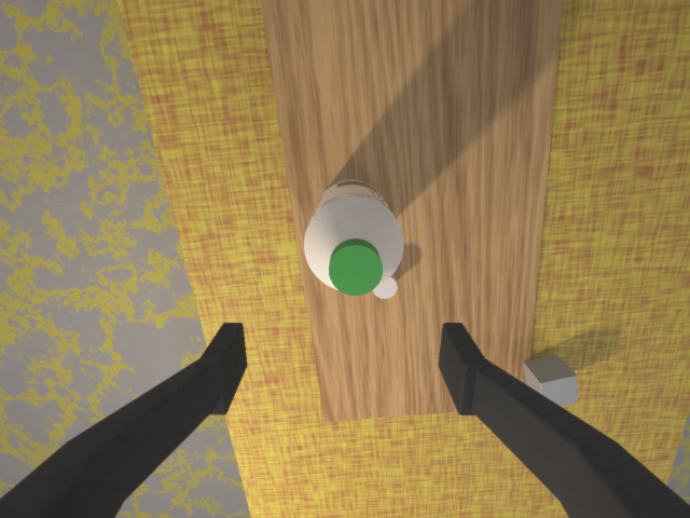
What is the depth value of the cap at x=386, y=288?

I'd estimate 329 millimeters.

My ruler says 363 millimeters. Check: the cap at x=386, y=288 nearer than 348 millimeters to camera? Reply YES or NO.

NO

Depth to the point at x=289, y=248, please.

378 millimeters.

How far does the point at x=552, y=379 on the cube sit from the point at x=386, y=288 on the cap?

218 millimeters

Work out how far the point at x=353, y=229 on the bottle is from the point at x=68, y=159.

Straight line: 1248 millimeters.

